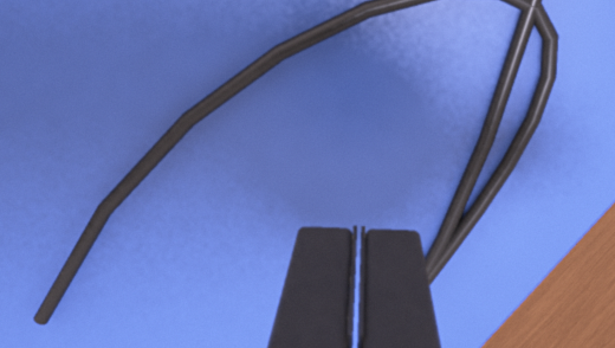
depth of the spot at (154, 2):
16.1 centimetres
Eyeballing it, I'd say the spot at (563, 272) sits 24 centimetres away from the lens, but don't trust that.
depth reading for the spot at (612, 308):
105.6 centimetres
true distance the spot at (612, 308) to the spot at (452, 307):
100.9 centimetres
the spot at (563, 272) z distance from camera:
103.5 centimetres
